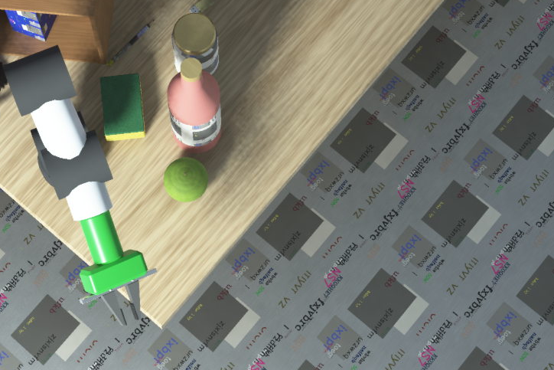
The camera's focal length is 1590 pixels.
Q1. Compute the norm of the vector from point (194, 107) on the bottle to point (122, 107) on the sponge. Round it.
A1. around 21 cm

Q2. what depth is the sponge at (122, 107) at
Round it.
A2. around 243 cm

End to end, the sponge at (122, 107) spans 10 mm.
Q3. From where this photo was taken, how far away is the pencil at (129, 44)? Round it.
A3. around 250 cm

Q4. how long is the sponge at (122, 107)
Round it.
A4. 10 mm can't be right. It looks like about 10 cm.

